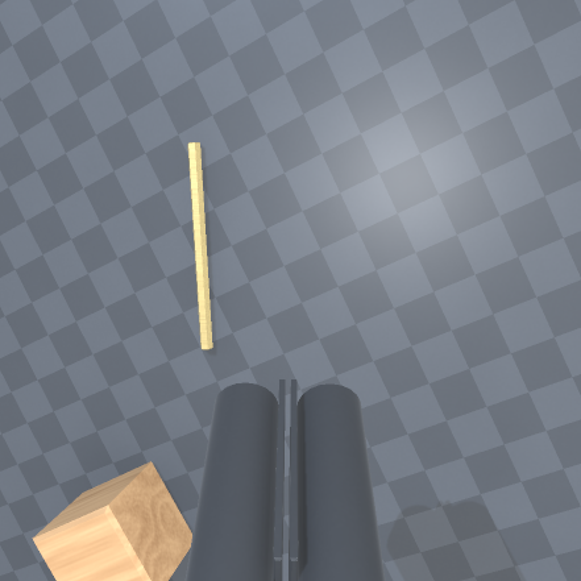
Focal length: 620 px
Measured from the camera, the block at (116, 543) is 16.6 cm away.
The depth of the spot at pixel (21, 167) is 18.2 cm.
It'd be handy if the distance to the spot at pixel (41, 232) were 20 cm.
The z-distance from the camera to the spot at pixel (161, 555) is 17.5 cm.
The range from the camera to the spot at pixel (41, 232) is 18.5 cm.
